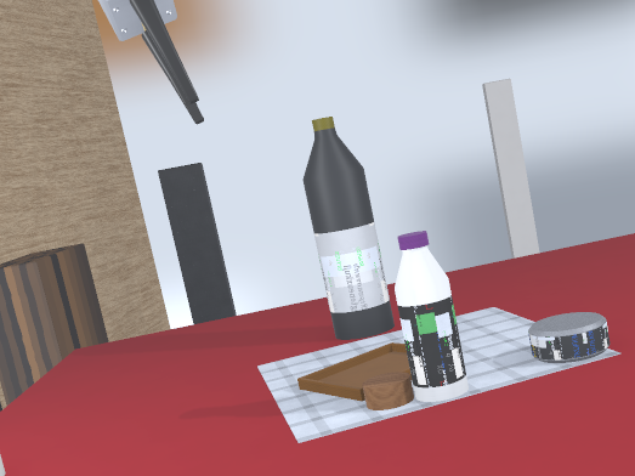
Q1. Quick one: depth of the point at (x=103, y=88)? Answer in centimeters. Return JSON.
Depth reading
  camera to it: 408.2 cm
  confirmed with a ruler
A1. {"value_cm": 408.2}

